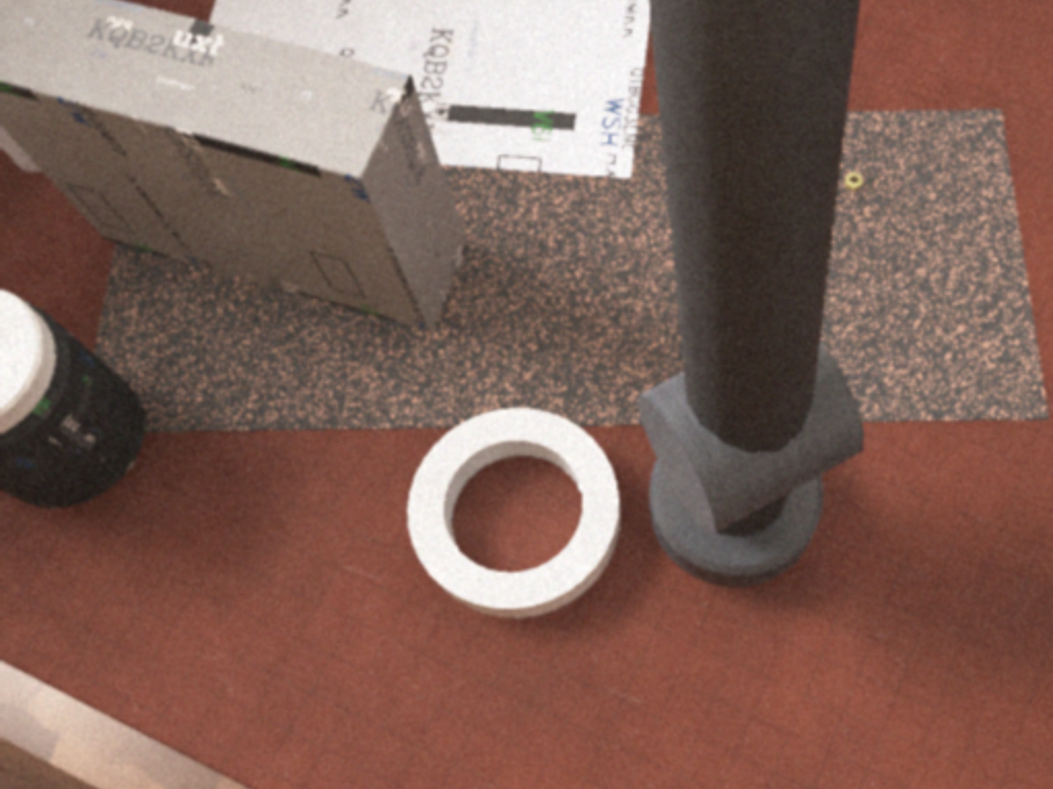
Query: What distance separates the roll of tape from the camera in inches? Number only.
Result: 22.6
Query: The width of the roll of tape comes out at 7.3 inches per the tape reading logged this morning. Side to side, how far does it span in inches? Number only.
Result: 7.3
